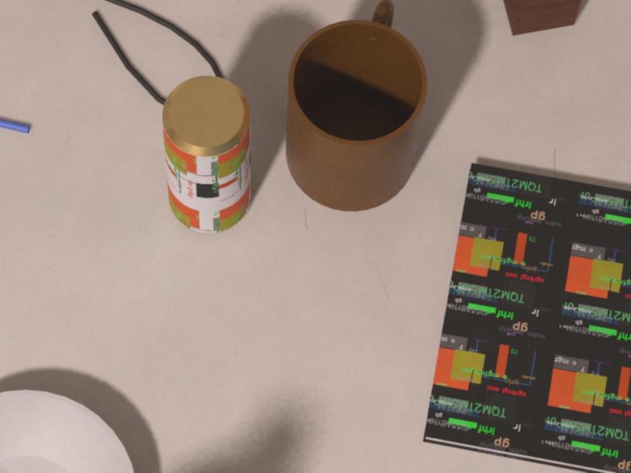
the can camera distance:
1.4 meters
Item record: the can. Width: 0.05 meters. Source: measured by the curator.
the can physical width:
0.05 meters
